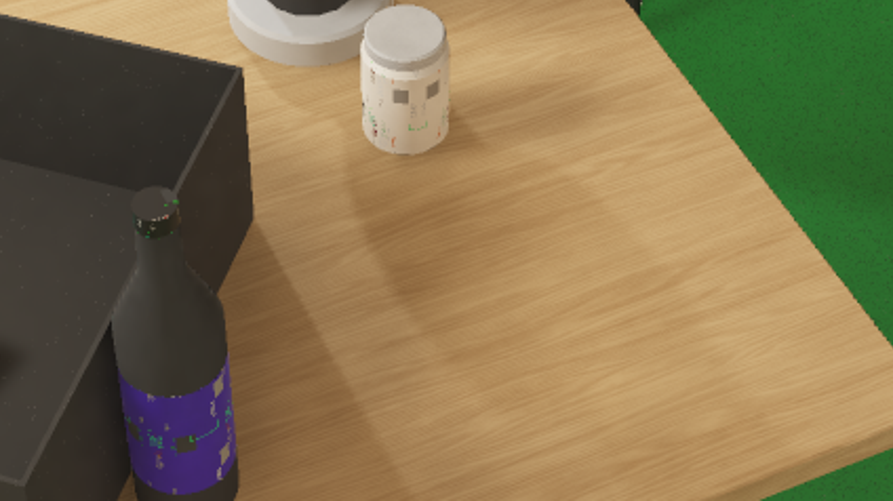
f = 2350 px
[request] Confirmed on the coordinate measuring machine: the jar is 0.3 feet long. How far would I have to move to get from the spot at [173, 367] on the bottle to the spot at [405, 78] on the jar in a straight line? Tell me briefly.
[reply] Straight line: 1 foot.
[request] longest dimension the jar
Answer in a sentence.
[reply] The answer is 0.3 feet.
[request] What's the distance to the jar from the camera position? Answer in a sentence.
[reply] That's 4.5 feet.
